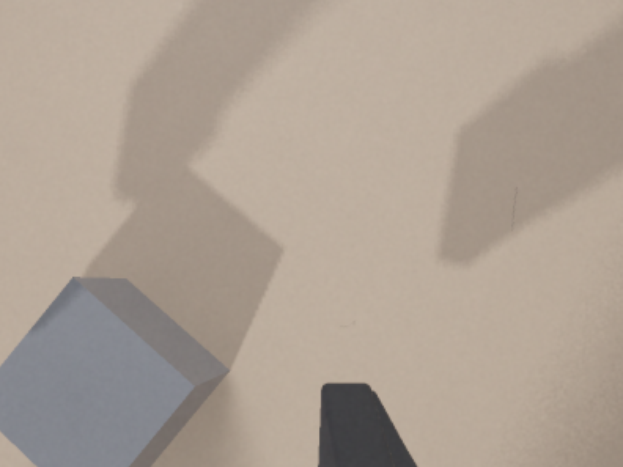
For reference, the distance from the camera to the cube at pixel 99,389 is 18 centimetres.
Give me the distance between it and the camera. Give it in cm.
18 centimetres
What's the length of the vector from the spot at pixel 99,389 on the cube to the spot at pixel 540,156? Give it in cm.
11.2 centimetres
